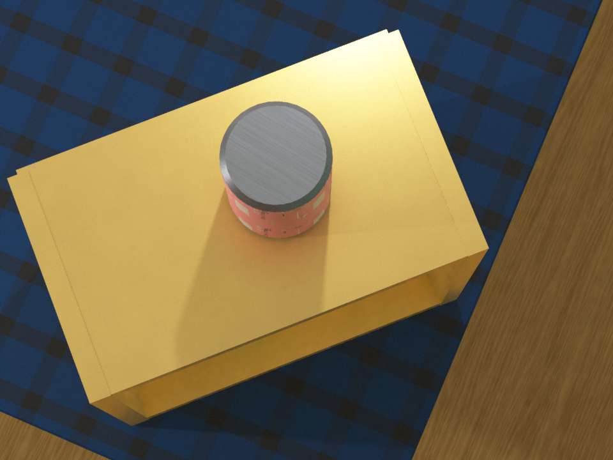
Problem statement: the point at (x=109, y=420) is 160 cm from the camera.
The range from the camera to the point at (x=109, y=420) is 160 cm.
